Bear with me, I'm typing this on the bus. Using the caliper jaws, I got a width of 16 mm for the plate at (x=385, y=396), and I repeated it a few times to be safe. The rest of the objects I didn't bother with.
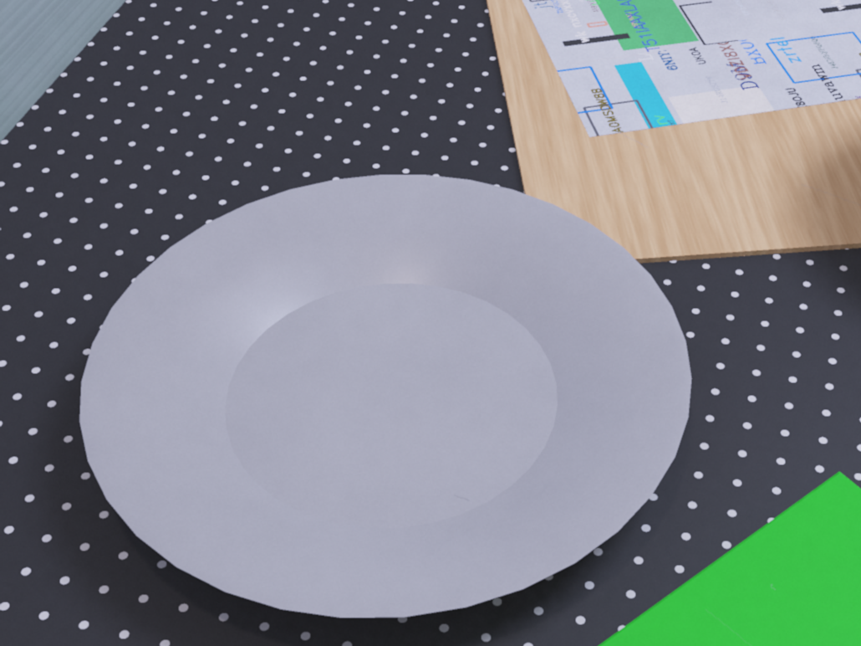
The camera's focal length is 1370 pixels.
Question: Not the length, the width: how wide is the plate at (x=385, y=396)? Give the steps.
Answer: 16 mm can't be right, so I'll go by the picture.
Distance from the camera ≈ 35.6 cm
Opposite edges: (81, 396), (689, 396)
Size in the image = 689 - 81 = 608 px
Actual size = distance from the camera · size in the image / focal length = 35.6 · 608 / 1370 = 15.8 cm
